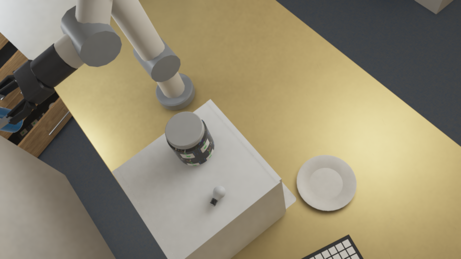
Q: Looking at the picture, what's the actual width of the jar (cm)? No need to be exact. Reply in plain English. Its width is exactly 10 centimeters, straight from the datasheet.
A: 10 centimeters
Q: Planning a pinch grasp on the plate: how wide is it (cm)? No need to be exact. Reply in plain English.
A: 19 centimeters wide.
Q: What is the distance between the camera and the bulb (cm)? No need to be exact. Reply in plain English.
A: The camera is 98 centimeters from the bulb.
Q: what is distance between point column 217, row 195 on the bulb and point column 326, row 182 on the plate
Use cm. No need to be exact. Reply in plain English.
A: It comes to 48 centimeters.
